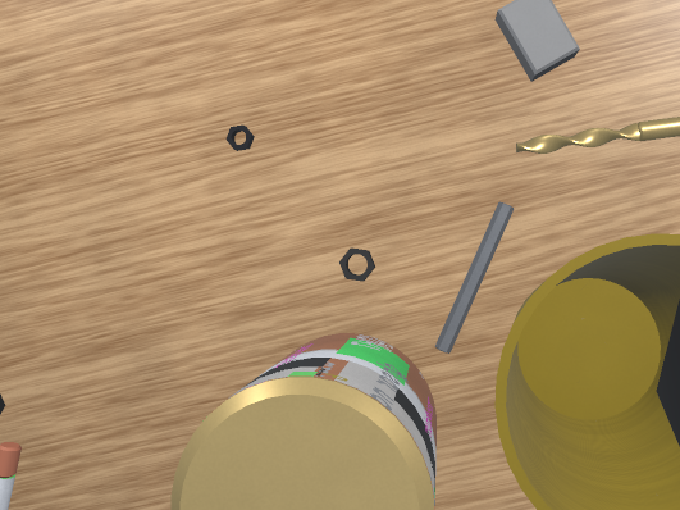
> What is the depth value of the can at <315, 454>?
20.3cm
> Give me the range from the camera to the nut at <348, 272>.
30.5cm
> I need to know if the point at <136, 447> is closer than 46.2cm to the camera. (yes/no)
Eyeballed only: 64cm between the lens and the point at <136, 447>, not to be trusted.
Yes
